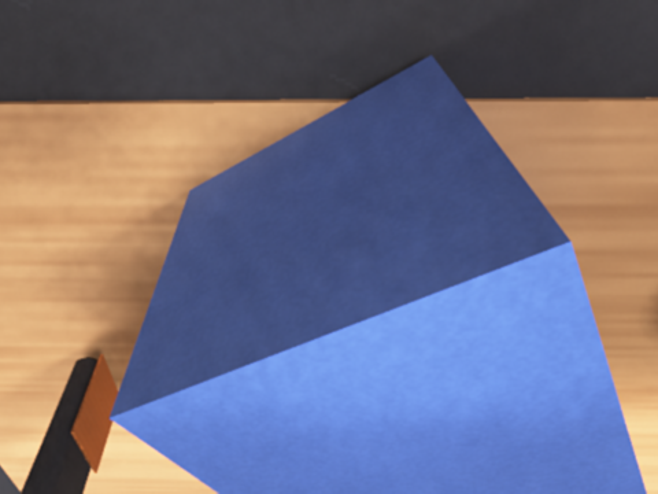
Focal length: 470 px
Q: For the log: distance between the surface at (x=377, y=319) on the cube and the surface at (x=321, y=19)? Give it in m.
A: ~0.057 m
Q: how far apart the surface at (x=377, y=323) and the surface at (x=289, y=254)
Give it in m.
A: ~0.018 m
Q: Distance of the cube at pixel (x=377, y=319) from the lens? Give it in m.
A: ~0.046 m
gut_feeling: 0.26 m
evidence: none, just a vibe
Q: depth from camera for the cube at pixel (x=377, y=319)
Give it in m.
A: ~0.046 m
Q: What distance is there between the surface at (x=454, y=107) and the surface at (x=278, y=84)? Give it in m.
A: ~0.034 m
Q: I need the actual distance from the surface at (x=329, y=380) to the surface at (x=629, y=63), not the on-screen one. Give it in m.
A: ~0.079 m
